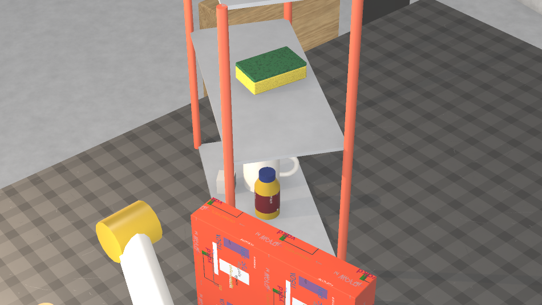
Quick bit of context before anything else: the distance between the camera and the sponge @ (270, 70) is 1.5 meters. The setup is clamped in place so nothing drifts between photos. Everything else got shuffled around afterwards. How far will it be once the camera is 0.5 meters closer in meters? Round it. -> 1 meter
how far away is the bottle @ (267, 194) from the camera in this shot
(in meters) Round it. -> Roughly 1.6 meters
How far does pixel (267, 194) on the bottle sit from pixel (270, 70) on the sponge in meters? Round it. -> Roughly 0.2 meters
